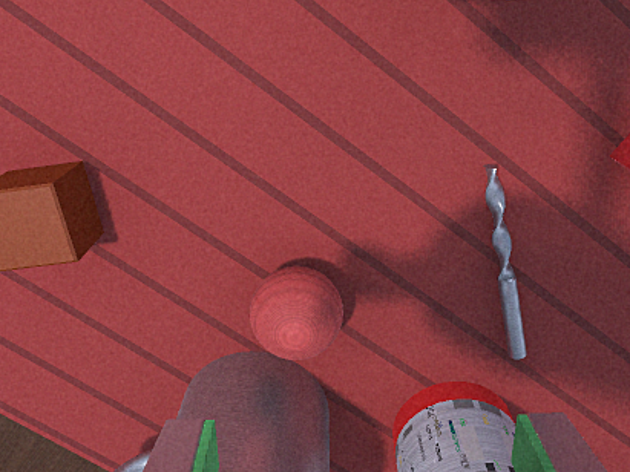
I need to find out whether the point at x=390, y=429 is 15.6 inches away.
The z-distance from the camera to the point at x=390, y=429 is 13 inches.
